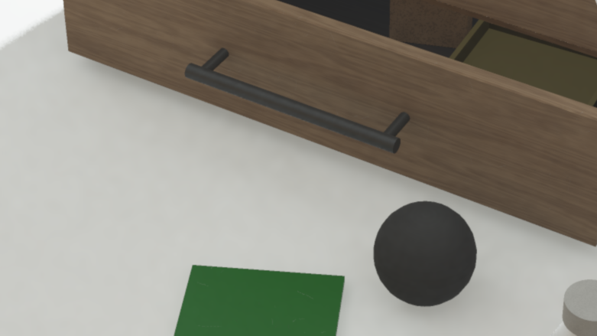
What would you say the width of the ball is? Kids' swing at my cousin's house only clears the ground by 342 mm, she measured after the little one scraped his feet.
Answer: 66 mm.
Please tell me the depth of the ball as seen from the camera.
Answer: 1076 mm.
